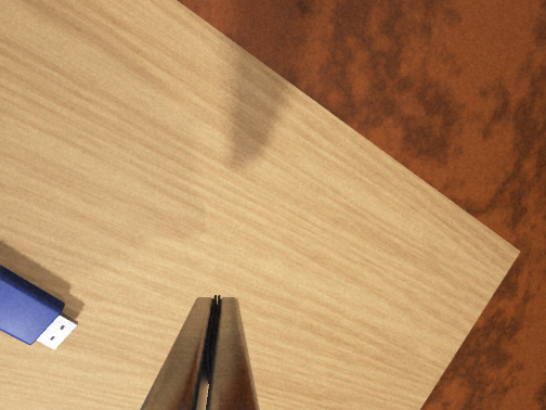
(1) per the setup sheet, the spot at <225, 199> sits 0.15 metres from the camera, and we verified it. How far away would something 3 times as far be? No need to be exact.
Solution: 0.45 metres
